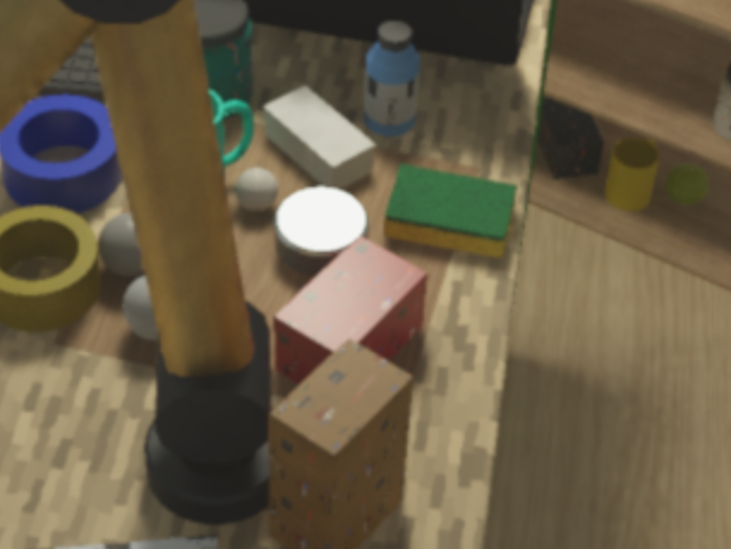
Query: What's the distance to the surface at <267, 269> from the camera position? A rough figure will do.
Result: Roughly 156 cm.
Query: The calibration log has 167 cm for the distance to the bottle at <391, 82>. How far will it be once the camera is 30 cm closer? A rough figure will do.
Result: 137 cm.
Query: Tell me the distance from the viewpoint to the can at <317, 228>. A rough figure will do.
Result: Roughly 158 cm.
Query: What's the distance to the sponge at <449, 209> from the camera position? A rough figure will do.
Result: Roughly 161 cm.
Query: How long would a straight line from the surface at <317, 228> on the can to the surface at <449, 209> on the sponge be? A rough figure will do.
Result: Roughly 13 cm.
